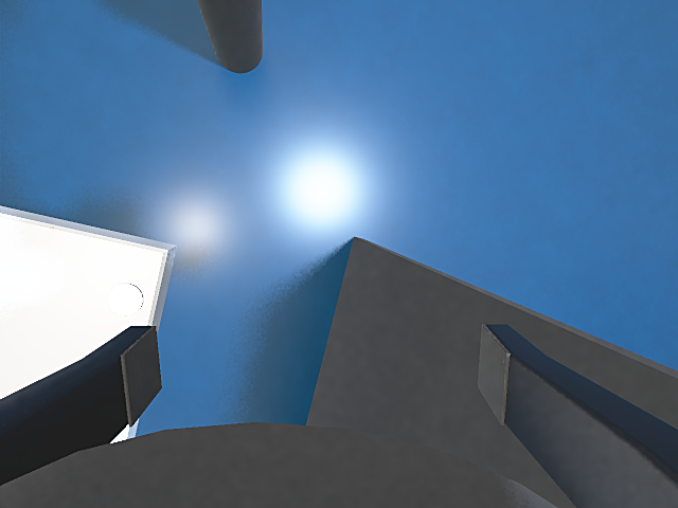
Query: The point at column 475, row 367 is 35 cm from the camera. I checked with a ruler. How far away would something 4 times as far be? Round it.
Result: 140 cm
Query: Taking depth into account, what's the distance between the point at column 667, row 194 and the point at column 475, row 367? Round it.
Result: about 95 cm
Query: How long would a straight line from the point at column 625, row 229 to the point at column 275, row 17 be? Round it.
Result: about 88 cm
